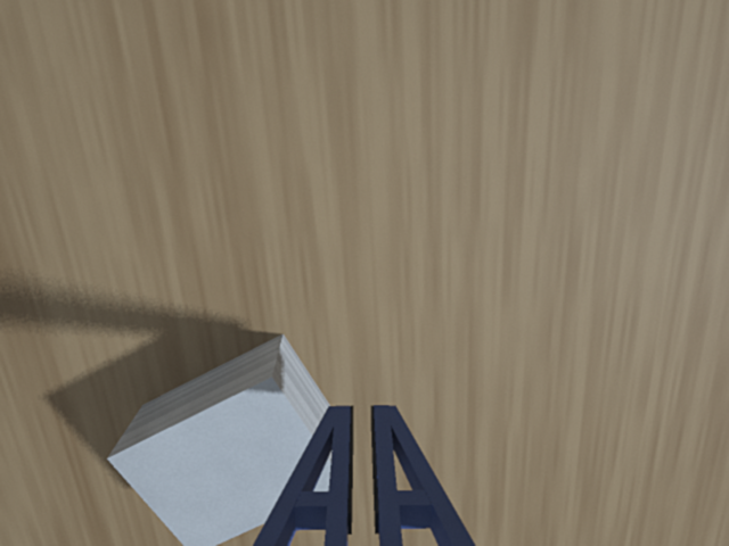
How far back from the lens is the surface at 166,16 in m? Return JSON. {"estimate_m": 0.104}
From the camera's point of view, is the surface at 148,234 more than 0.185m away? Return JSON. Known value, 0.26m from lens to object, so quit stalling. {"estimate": true}
